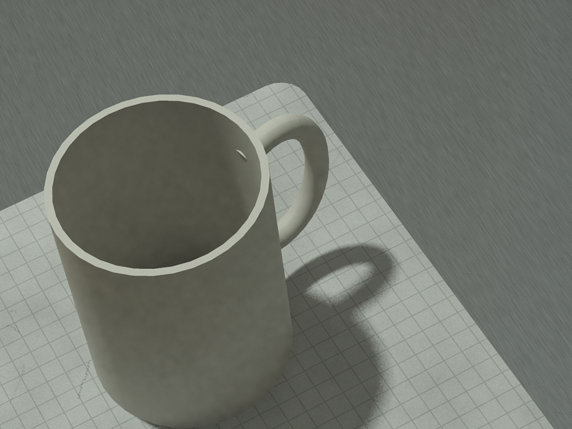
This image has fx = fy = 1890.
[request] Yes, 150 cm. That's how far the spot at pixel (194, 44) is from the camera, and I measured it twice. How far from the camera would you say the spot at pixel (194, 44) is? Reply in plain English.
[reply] Along the camera's viewing axis, the spot at pixel (194, 44) is 150 cm out.
